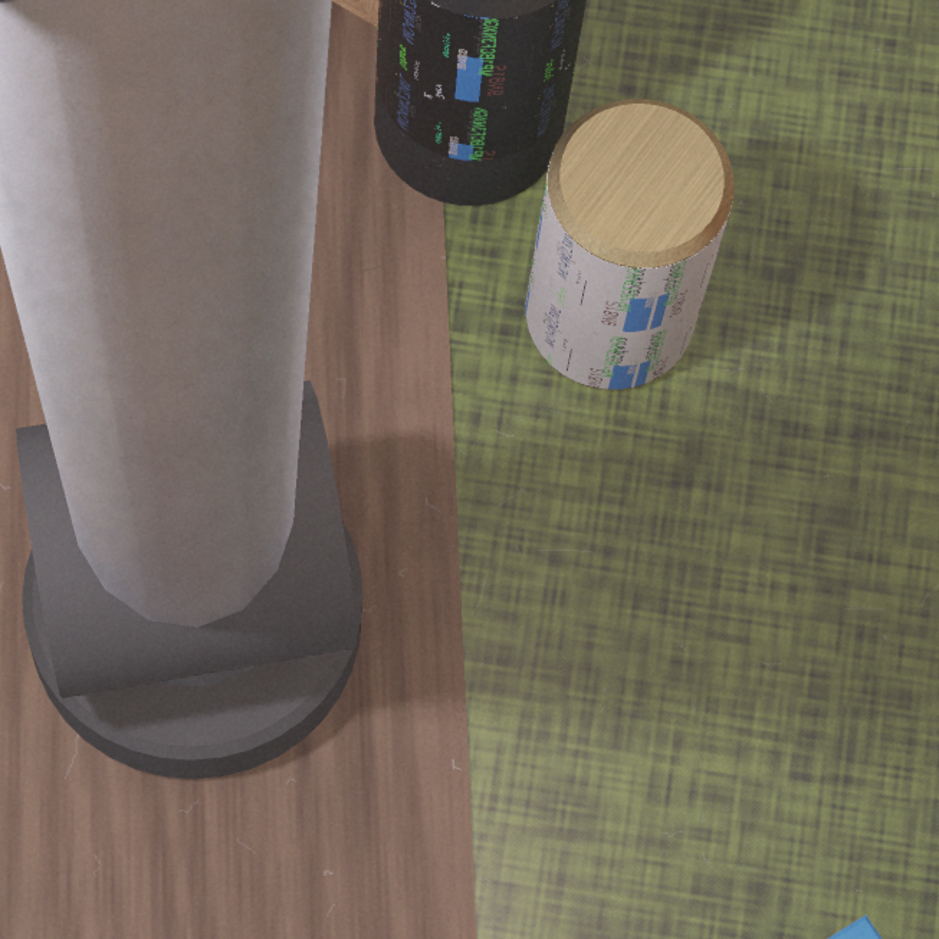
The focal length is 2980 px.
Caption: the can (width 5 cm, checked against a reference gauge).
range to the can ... 81.5 cm.
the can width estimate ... 5 cm.
